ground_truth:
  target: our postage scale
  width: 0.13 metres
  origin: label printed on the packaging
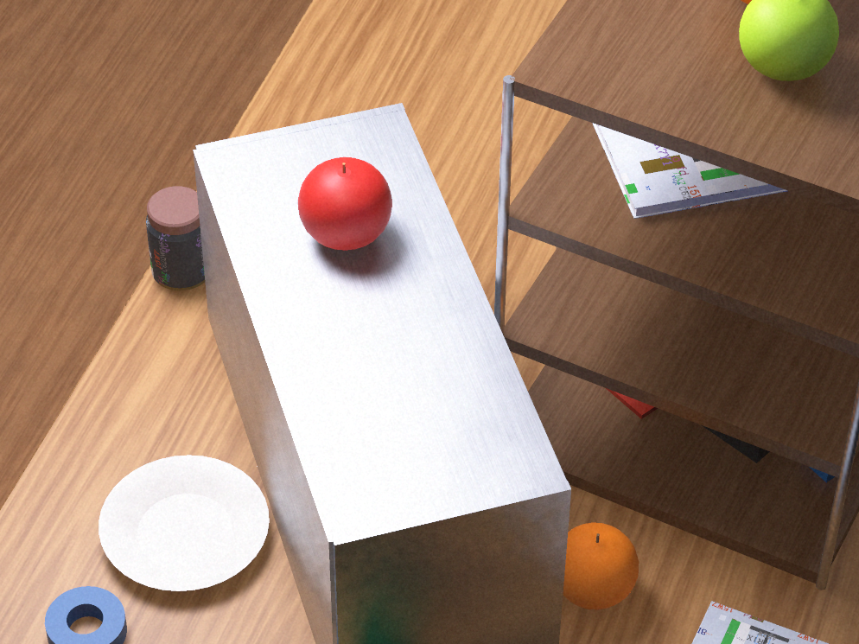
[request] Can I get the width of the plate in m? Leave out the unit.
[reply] 0.15
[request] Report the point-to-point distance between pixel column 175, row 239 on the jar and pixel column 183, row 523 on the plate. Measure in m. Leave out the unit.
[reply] 0.3
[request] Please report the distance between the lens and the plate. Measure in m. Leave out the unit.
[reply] 2.19
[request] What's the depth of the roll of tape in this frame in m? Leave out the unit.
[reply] 2.08
